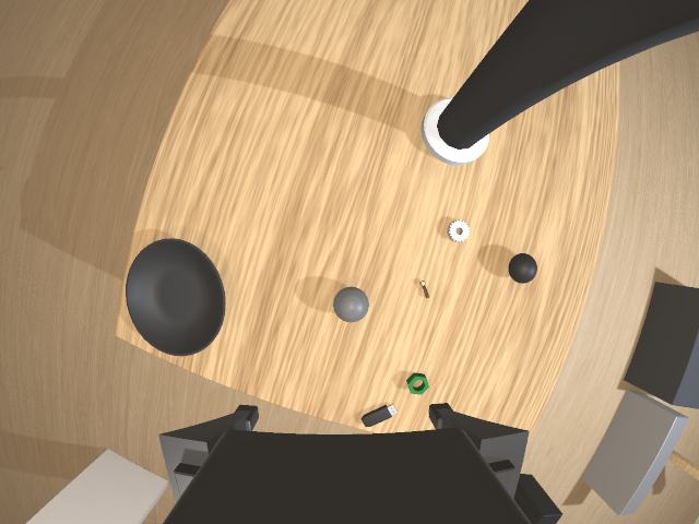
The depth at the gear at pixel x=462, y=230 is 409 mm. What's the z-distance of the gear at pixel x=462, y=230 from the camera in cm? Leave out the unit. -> 40.9
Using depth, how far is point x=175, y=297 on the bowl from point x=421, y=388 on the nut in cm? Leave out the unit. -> 35.4
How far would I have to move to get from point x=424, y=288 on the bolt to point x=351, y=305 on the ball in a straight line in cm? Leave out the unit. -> 10.1
